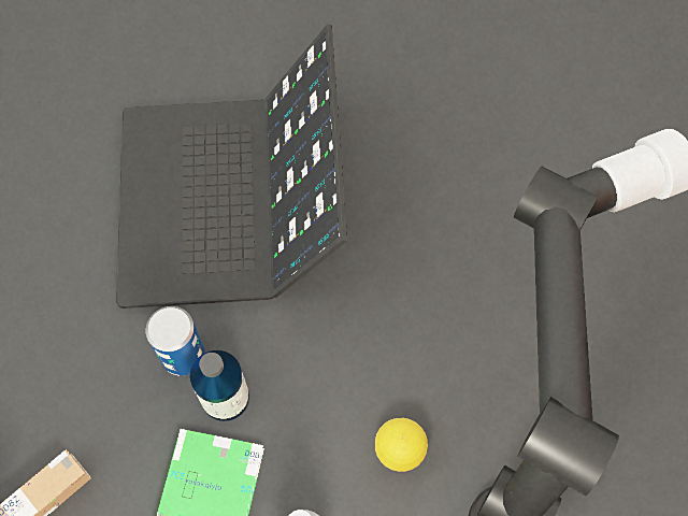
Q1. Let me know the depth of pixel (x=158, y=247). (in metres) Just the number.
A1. 1.47

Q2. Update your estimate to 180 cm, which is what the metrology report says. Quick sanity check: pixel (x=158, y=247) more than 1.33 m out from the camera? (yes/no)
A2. Yes.

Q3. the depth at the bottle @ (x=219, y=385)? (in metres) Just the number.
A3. 1.54

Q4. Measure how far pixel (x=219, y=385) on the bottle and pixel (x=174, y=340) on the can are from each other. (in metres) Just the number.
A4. 0.12

